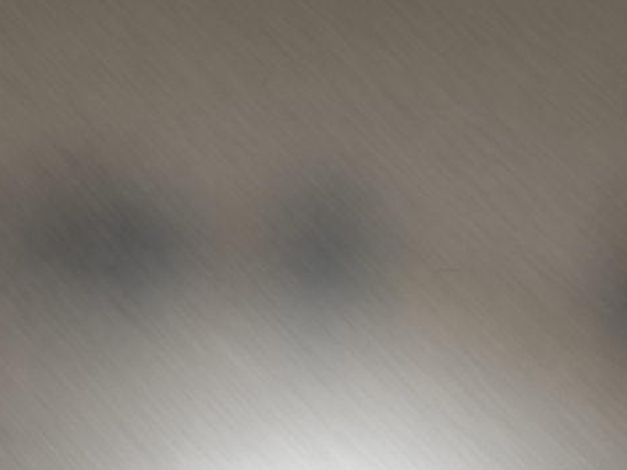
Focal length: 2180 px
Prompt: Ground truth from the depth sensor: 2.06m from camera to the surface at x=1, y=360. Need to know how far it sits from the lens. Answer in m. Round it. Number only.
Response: 2.06

